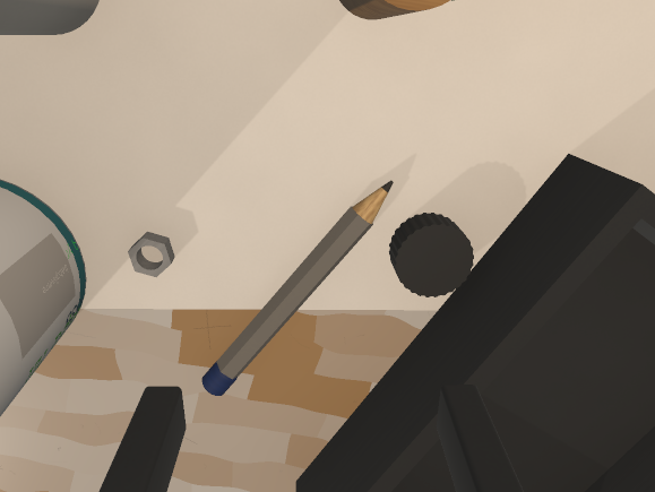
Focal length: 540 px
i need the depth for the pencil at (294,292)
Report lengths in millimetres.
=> about 187 millimeters
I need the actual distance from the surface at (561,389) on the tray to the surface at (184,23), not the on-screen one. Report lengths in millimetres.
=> about 193 millimeters
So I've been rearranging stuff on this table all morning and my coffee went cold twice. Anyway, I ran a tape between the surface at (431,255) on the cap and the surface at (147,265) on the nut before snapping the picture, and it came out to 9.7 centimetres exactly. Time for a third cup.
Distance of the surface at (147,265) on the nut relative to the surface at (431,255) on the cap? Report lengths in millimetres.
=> 97 millimeters
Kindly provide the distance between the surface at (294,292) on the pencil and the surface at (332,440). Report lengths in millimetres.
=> about 74 millimeters
